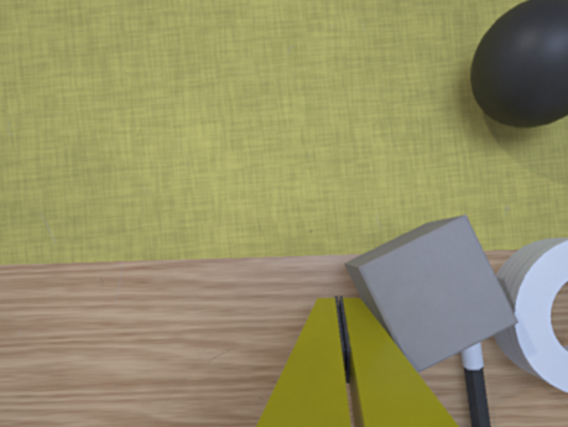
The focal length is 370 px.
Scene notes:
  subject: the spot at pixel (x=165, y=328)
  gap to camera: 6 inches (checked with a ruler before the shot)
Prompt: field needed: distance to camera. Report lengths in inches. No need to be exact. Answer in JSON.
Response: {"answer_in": 6}

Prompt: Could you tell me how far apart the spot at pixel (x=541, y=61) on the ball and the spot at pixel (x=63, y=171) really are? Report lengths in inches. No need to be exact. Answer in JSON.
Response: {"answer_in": 7}

